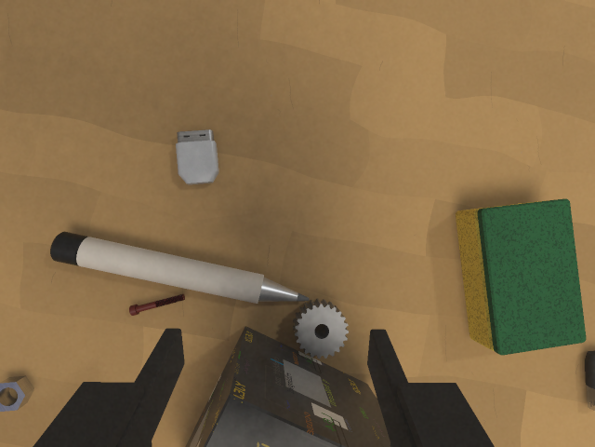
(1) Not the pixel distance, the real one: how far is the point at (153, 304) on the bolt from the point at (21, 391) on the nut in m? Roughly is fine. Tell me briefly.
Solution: Around 0.09 meters, point to point.
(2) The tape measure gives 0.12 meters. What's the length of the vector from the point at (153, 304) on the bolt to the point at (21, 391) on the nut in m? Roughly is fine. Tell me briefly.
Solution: 0.12 meters
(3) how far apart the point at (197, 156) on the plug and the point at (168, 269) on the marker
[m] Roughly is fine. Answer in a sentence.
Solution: It comes to 0.09 meters.
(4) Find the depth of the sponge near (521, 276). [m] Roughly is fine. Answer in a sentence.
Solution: The depth is 0.28 meters.
